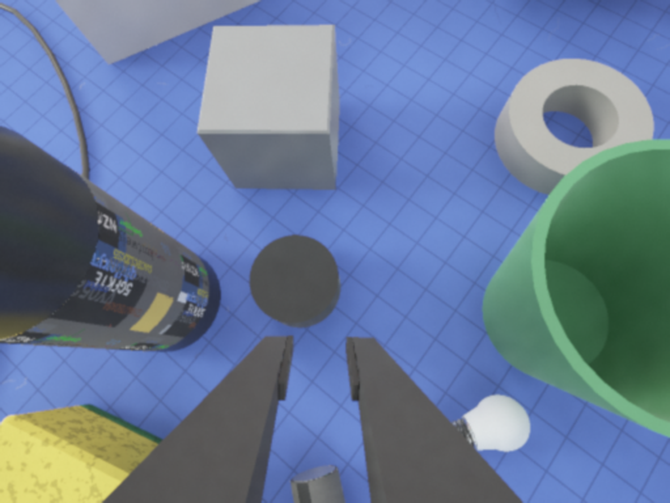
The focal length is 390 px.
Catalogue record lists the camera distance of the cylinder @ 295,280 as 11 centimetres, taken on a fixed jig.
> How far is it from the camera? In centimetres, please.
That's given as 11 centimetres.
